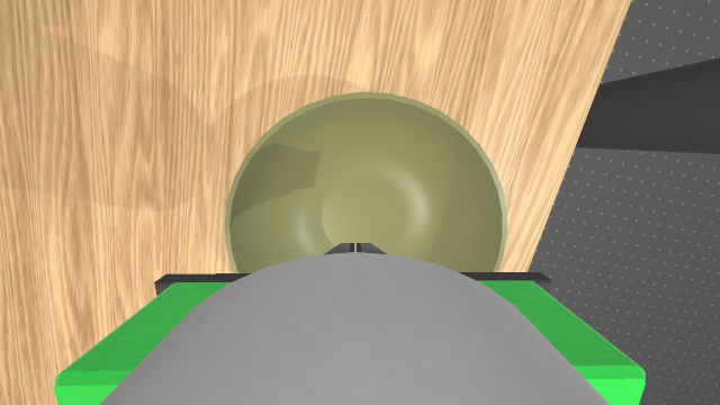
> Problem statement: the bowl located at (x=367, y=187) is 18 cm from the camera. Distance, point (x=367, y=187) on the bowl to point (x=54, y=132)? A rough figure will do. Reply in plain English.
Measured point to point, point (x=367, y=187) on the bowl and point (x=54, y=132) are 21 cm apart.
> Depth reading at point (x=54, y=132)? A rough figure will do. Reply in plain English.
The camera is separated from point (x=54, y=132) by 17 cm.
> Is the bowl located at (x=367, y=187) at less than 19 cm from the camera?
yes
